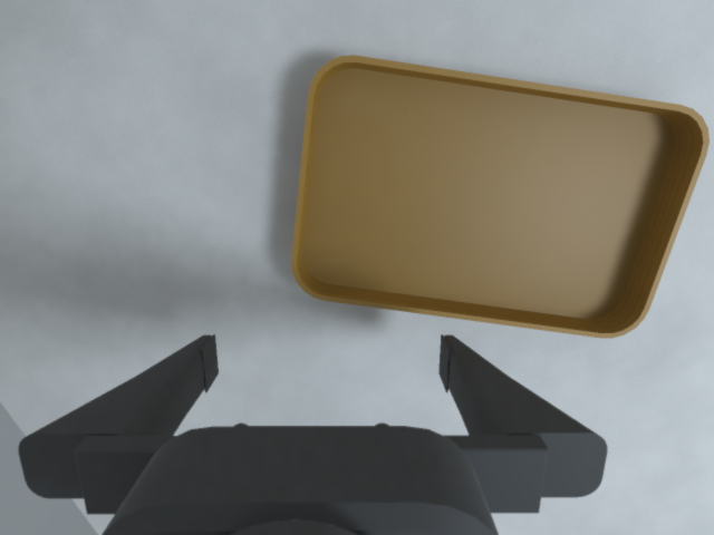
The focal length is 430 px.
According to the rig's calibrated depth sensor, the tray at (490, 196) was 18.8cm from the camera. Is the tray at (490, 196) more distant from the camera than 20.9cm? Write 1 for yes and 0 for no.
0
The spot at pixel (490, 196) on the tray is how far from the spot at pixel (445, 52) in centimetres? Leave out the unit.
6.2
